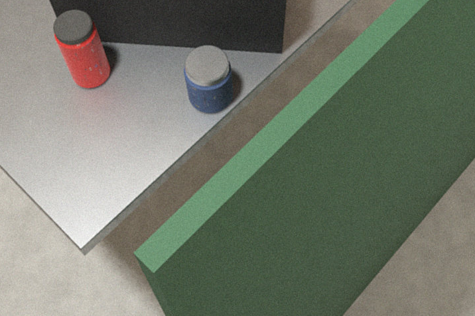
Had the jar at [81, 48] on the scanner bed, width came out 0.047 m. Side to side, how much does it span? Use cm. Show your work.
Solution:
True span = 4.7 cm (from the question)
So the width is 4.7 cm.
